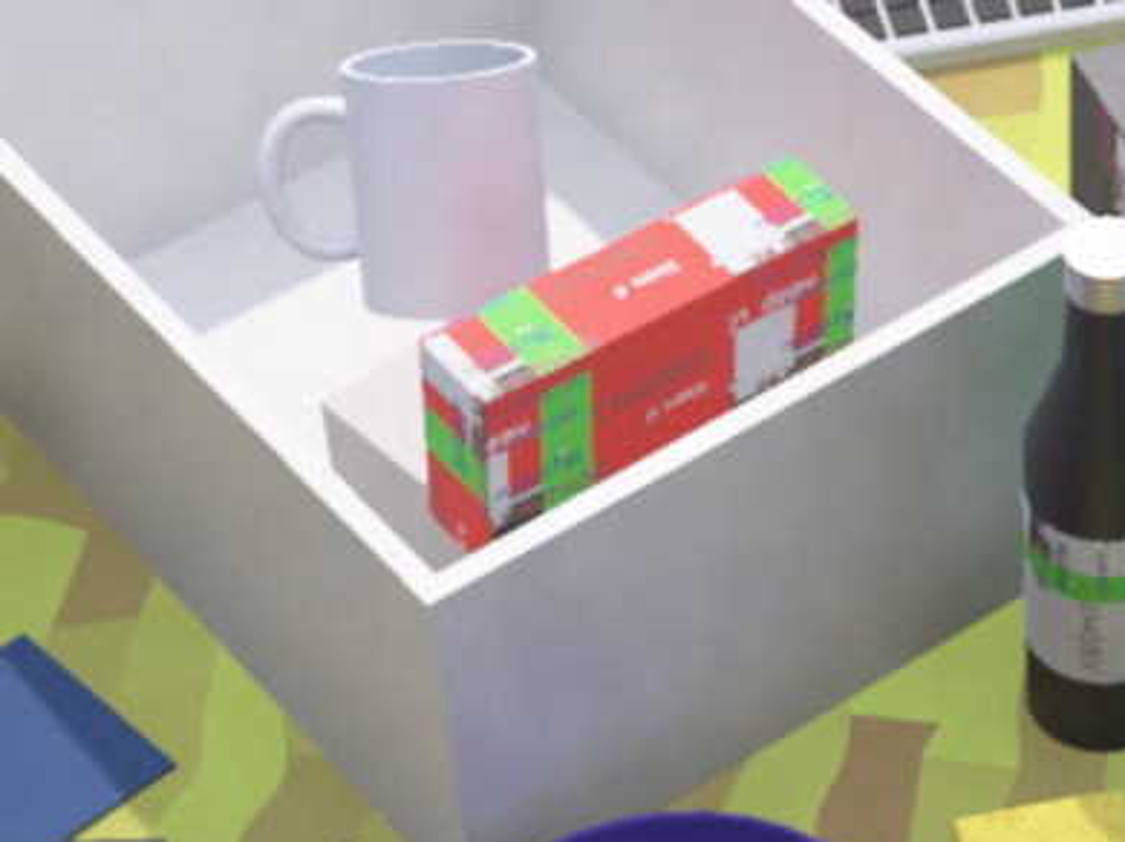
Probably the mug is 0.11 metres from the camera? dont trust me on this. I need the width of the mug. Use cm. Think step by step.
Depth ≈ 170.9 cm
Endpoints: (261, 195), (543, 173)
Span in pixels = √((543 - 261)² + (195 - 173)²) = 283 px
Focal length ≈ 4360 px
True span = depth × span in pixels / focal length = 170.9 × 283 / 4360 = 11.1 cm
